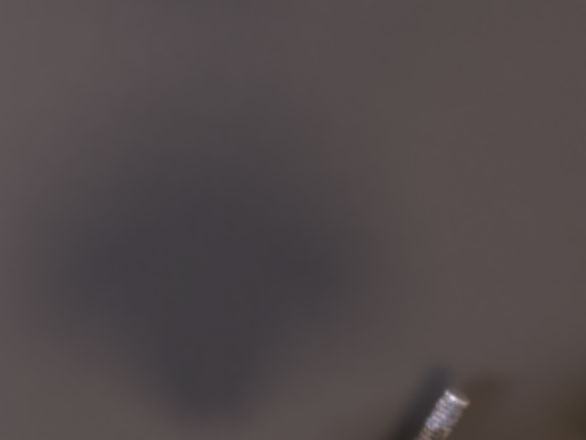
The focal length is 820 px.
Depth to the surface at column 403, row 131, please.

Estimated at 5.7 in.

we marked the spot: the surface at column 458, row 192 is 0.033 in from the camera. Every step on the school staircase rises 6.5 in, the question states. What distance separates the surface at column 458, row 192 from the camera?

That 0.033 in doesn't fit this picture. I'd estimate 5.9 in.

